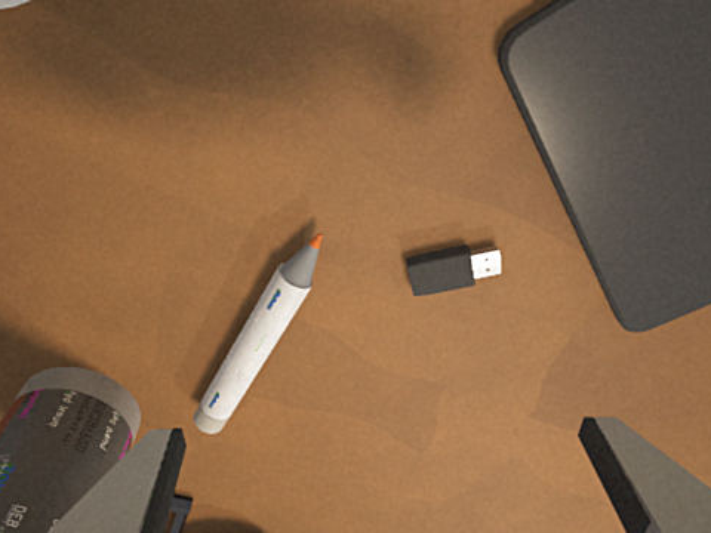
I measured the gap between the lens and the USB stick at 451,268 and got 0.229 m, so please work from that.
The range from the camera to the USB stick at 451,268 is 0.229 m.
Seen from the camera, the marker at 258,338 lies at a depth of 0.235 m.
